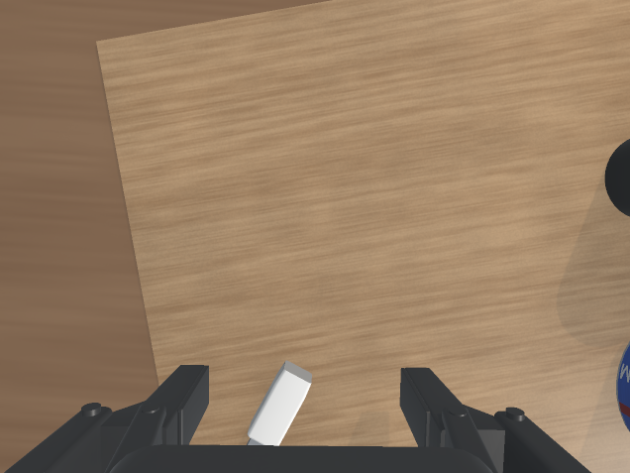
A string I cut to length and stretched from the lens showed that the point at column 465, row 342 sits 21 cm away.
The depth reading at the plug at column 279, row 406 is 19.6 cm.
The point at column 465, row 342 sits 21 cm from the camera.
